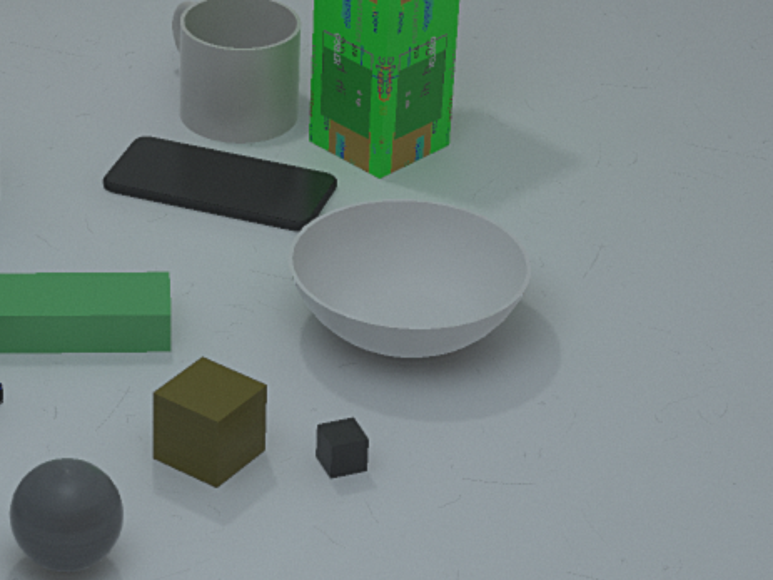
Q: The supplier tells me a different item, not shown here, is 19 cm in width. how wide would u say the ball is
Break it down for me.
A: Distance ≈ 157.5 cm
Opposite edges: (10, 514), (122, 514)
Size in the image = 122 − 10 = 112 px
Focal length ≈ 2720 px
Actual size = distance × size in the image ÷ focal length = 157.5 × 112 ÷ 2720 = 6.5 cm
